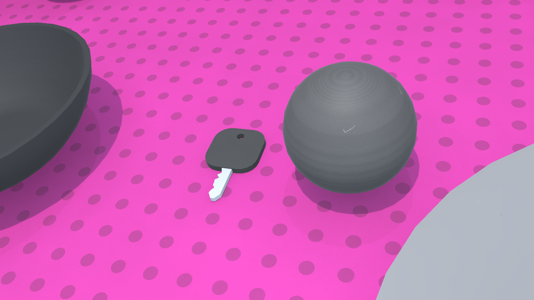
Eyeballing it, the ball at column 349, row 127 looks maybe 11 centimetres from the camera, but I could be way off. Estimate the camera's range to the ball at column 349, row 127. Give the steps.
True span ≈ 5.4 cm
Opposite edges: (284, 142), (415, 113)
Span in the image = √((415 − 284)² + (142 − 113)²) = 134 px
Focal length ≈ 510 px
Depth = focal length × true span ÷ span in the image = 510 × 5.4 ÷ 134 = 20.6 cm
